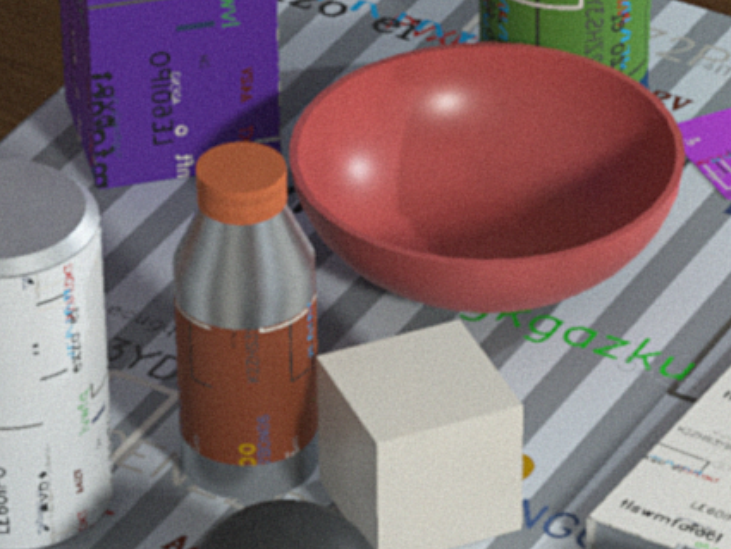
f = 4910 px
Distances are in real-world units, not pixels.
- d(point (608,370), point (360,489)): 0.4 ft.
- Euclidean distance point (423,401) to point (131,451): 0.4 ft.
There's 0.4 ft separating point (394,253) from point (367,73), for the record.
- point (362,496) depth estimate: 5.7 ft.
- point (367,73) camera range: 6.3 ft.
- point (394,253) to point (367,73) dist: 0.4 ft.
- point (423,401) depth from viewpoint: 5.7 ft.
